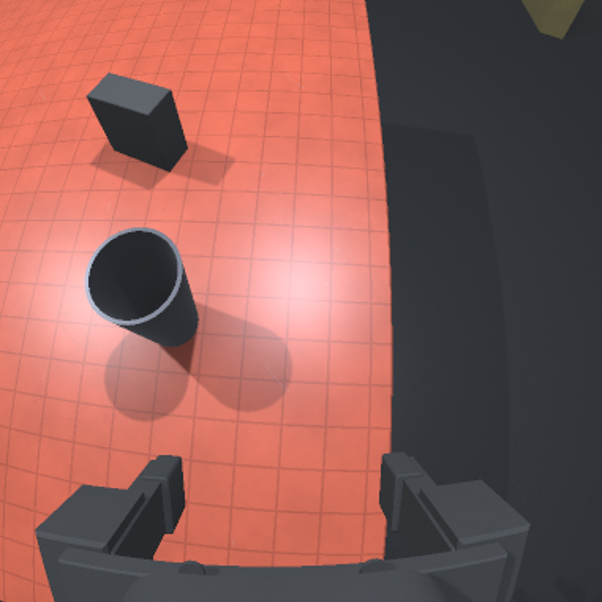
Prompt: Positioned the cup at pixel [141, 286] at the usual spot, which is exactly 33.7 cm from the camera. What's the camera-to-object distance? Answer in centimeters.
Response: 33.7

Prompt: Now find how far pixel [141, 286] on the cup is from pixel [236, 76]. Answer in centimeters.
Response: 30.6

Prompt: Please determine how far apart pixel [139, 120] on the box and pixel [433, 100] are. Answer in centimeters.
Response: 144.1

